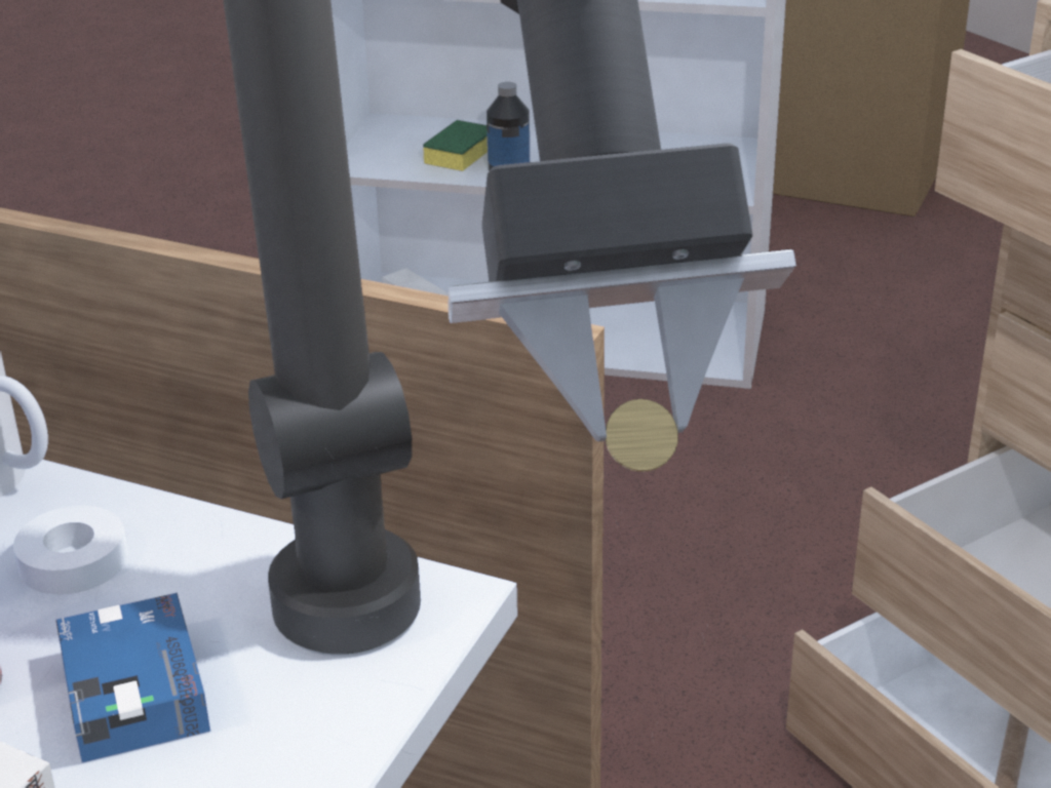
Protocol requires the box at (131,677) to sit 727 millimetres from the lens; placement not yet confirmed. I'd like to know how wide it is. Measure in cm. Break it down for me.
Depth ≈ 91.0 cm
Endpoints: (67, 691), (195, 663)
Size in the image = √((195 − 67)² + (691 − 663)²) = 131 px
Focal length ≈ 1640 px
Physical size = depth × size in the image ÷ focal length = 91.0 × 131 ÷ 1640 = 7.3 cm
